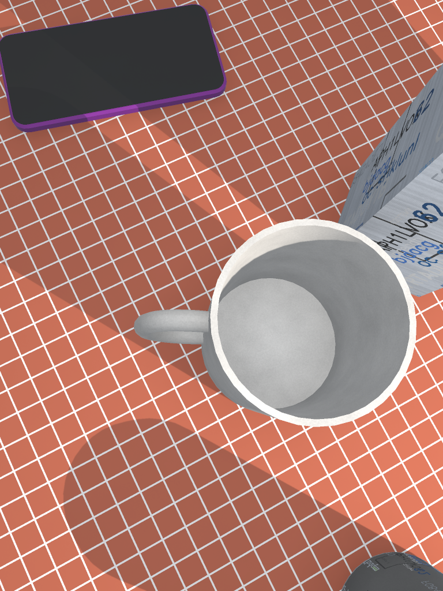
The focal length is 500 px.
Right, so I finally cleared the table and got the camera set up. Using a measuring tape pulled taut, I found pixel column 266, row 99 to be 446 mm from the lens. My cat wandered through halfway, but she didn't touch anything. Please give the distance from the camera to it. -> 446 mm.
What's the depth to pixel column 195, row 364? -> 398 mm.
